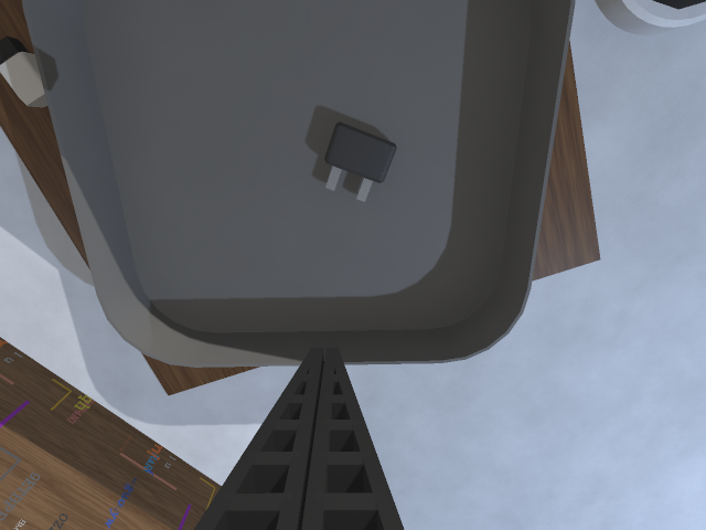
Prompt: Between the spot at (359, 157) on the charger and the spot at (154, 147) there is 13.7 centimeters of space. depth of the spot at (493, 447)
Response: 35 centimeters

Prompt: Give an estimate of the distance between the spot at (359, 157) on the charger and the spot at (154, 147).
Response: 13.7 centimeters

